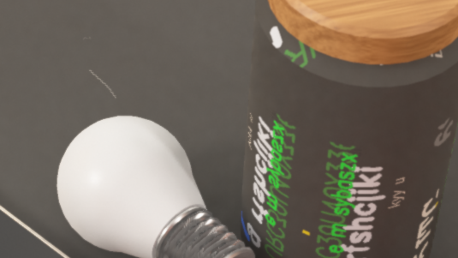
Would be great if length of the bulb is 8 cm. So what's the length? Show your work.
Depth ≈ 54.8 cm
Edges: (66, 152), (254, 255)
Apparent size = √((254 − 66)² + (255 − 152)²) = 214 px
Focal length ≈ 1570 px
True size = depth × apparent size ÷ focal length = 54.8 × 214 ÷ 1570 = 7.5 cm
